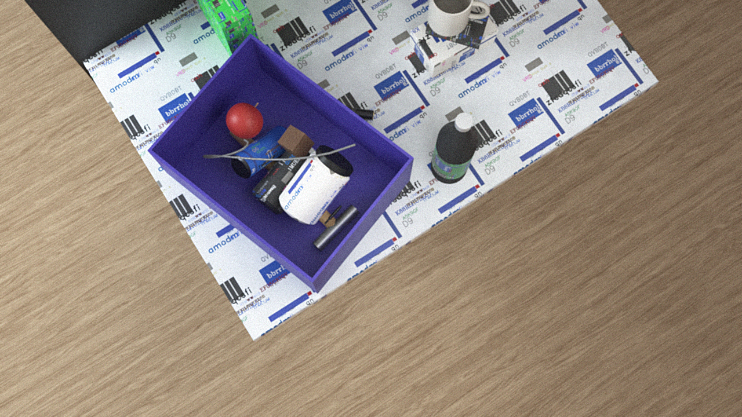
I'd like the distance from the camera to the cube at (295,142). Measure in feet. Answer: Somewhere near 5.6 feet.
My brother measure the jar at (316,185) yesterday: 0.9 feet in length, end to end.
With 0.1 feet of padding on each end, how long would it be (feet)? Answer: That comes to 1.1 feet.
